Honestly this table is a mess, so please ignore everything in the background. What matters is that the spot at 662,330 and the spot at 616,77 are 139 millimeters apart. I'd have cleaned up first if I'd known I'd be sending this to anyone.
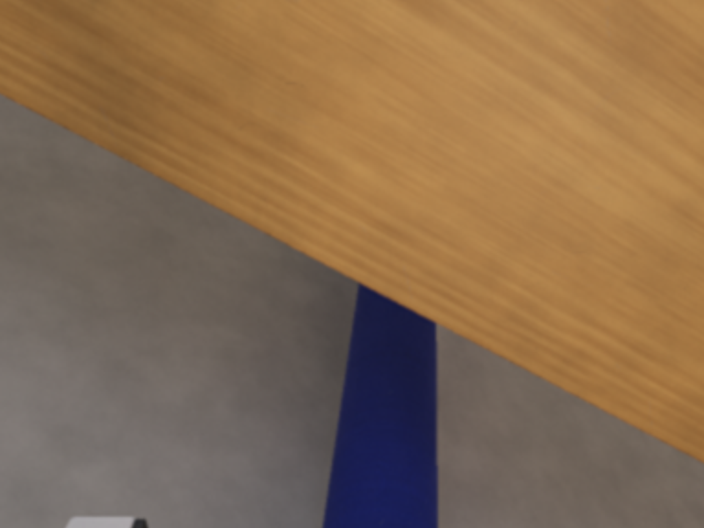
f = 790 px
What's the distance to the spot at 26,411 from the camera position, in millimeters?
The camera is 602 millimeters from the spot at 26,411.
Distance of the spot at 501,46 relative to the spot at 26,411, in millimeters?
449 millimeters
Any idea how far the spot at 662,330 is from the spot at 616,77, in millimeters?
Based on your figure, 139 millimeters.
